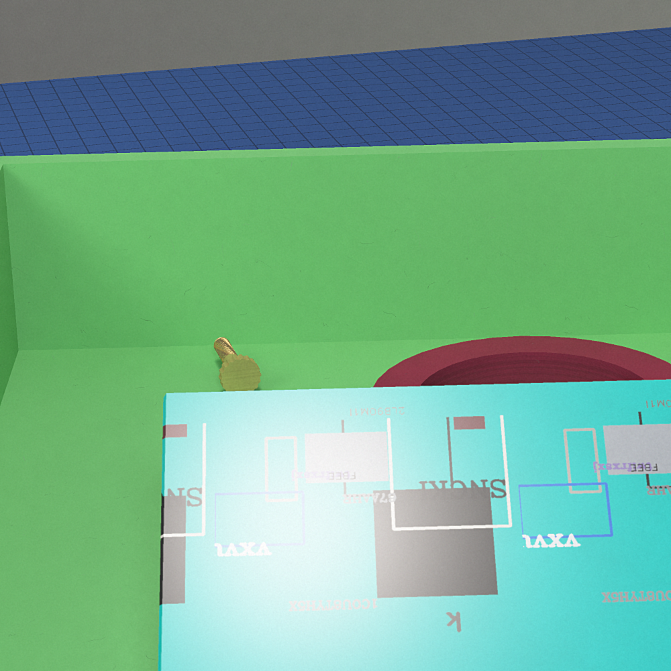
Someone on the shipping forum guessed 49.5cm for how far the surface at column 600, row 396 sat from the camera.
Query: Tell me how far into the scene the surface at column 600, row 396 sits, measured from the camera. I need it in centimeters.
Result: Approx. 51.5cm
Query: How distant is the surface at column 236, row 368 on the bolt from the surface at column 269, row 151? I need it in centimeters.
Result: Approx. 8.5cm
